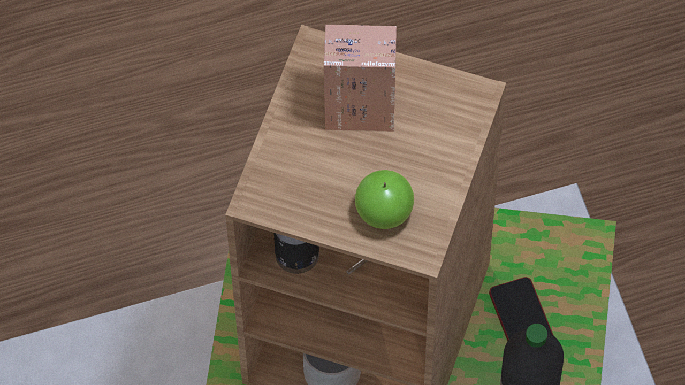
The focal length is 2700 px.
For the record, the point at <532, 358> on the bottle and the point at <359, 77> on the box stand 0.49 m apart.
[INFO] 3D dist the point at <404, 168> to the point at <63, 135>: 1.57 m
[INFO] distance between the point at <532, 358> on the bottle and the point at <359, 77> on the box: 0.49 m
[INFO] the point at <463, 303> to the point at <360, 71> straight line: 0.53 m
